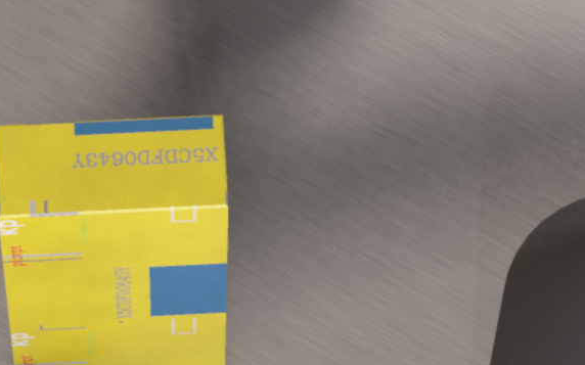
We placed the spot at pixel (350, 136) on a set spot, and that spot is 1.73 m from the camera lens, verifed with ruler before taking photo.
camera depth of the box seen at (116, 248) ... 1.55 m
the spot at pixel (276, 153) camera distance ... 1.73 m
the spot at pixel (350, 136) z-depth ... 1.73 m
